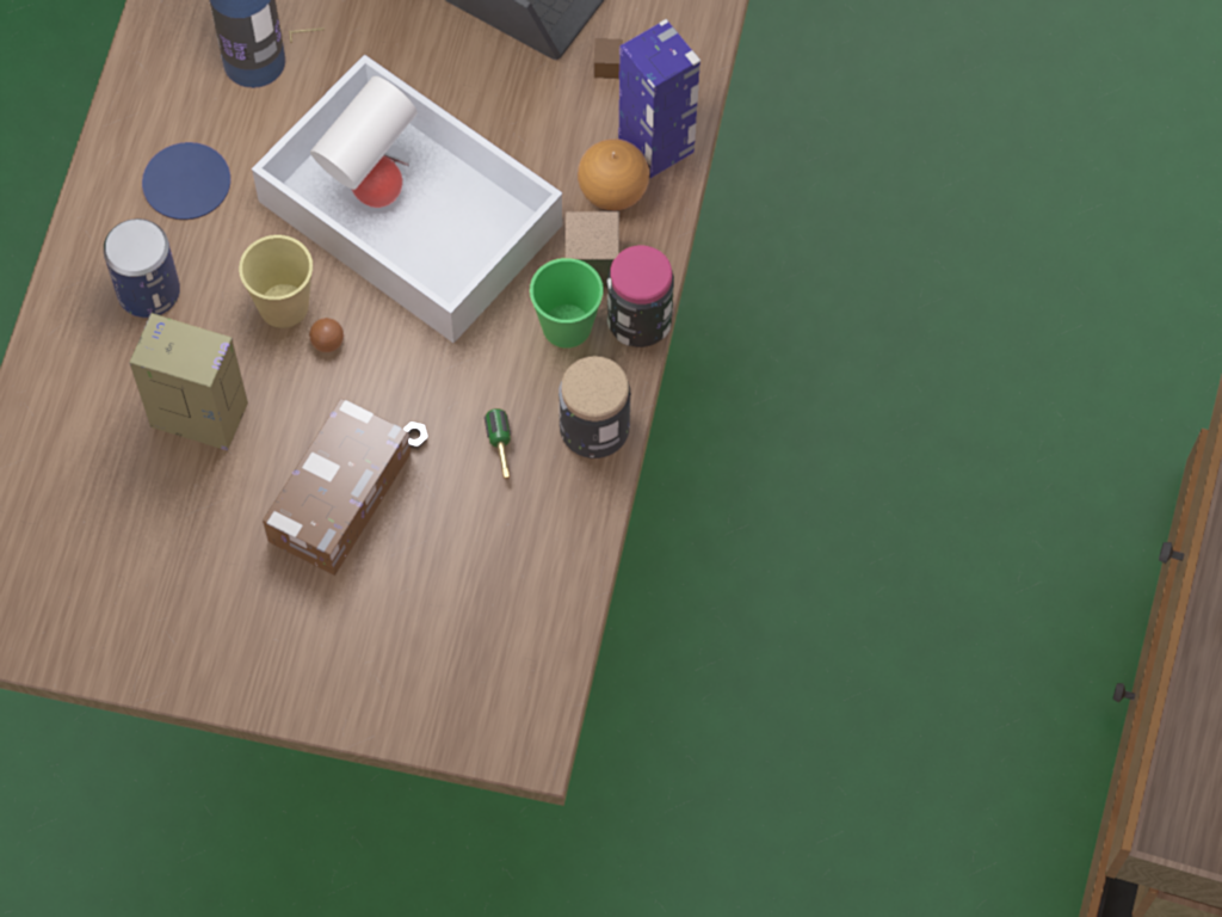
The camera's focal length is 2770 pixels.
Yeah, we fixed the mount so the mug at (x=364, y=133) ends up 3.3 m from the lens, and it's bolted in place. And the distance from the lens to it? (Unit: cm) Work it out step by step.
Distance = 330.0 cm (as stated)
So the depth is 330.0 cm.
